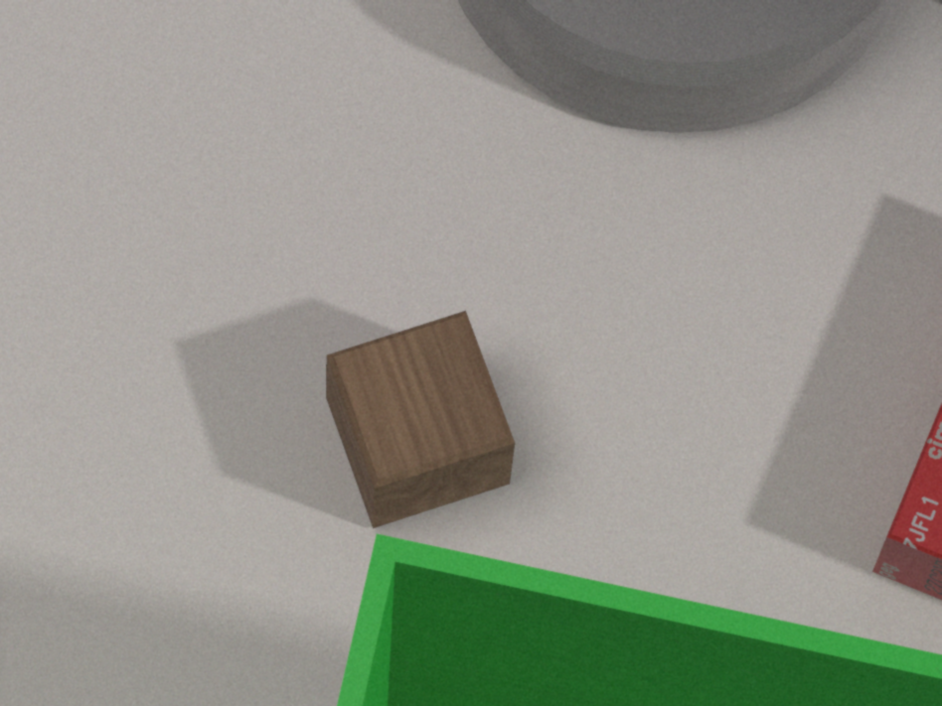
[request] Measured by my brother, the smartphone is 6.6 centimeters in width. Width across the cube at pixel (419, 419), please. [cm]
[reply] 3.6
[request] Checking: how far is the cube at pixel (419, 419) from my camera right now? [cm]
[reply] 96.9
